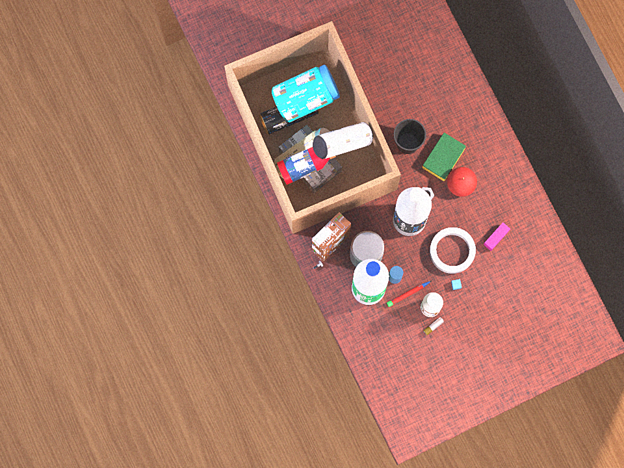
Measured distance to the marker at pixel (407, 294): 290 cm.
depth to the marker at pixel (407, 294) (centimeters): 290
